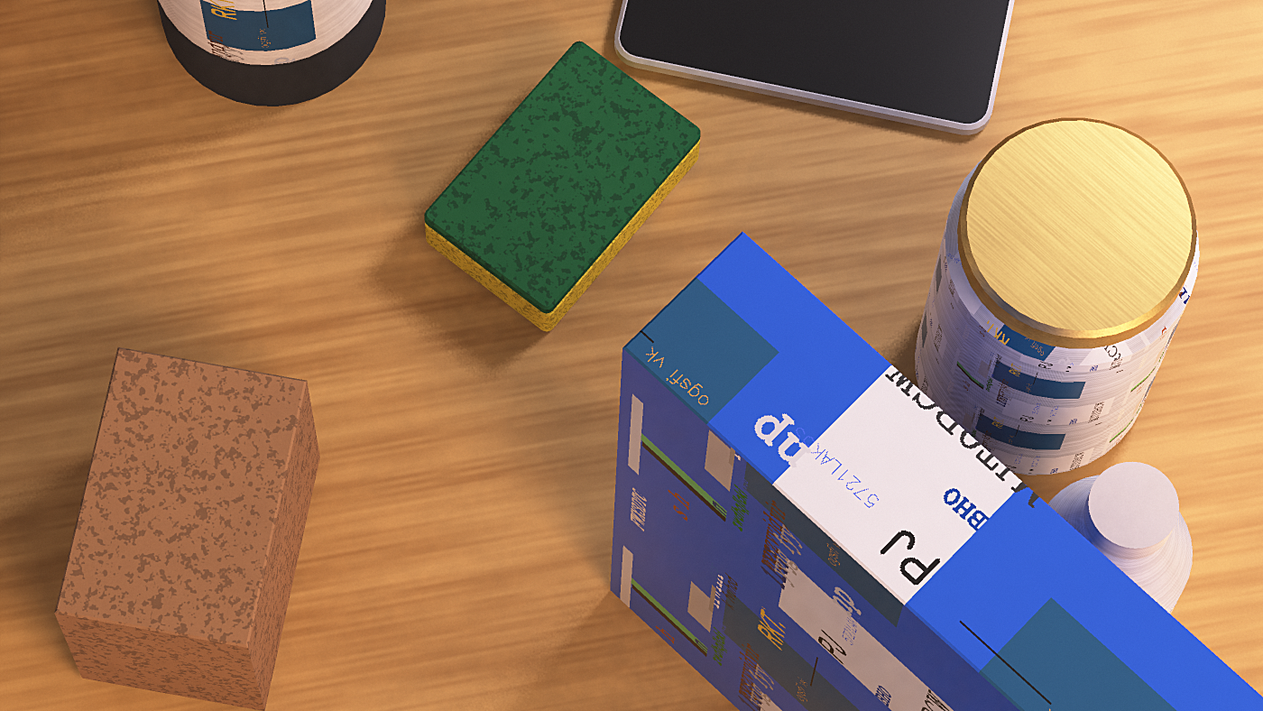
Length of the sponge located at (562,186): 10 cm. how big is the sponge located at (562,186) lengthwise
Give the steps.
True size = 10.0 cm (your figure)
Answer: 10.0 cm
